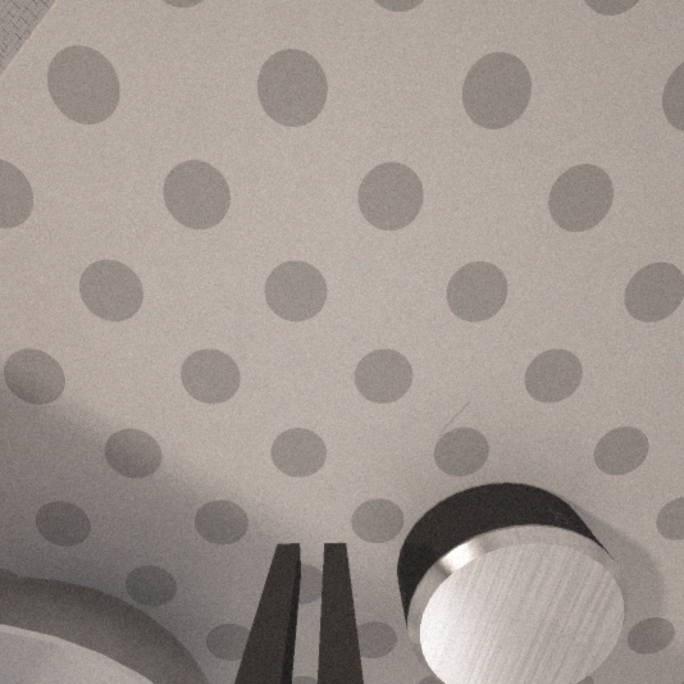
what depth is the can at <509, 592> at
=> 6.7 in
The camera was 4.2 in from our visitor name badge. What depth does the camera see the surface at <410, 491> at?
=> 7.8 in
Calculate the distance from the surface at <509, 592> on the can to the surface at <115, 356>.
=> 6.7 in
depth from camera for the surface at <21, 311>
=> 6.6 in
